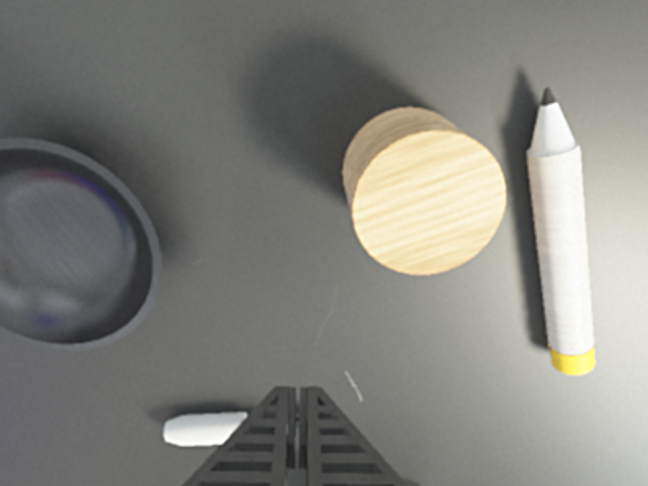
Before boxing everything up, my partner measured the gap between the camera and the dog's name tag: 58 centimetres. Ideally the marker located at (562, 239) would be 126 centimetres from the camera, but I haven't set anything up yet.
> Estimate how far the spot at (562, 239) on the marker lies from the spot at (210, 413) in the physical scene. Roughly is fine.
Around 16 centimetres, point to point.
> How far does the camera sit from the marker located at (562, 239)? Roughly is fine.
Around 18 centimetres.
